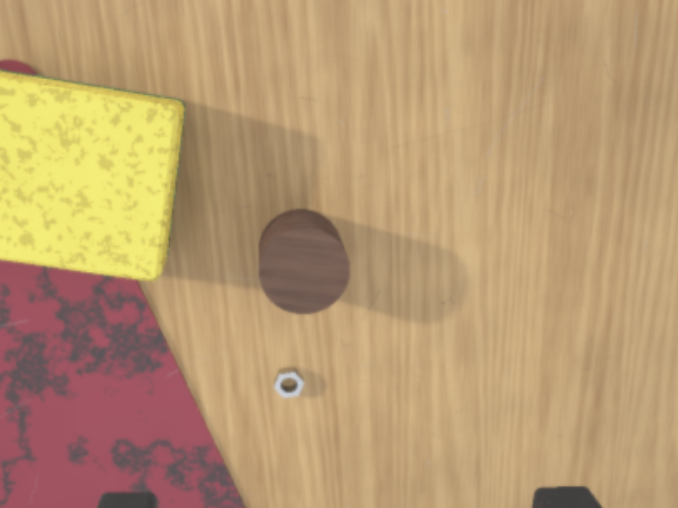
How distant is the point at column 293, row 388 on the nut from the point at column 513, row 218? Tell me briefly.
roughly 131 mm
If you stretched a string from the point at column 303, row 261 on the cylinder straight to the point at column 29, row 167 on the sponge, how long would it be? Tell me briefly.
Looks like 116 mm.
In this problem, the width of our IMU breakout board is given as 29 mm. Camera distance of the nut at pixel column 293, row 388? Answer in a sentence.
It's 343 mm away.
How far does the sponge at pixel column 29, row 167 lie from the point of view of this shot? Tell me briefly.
268 mm or so.
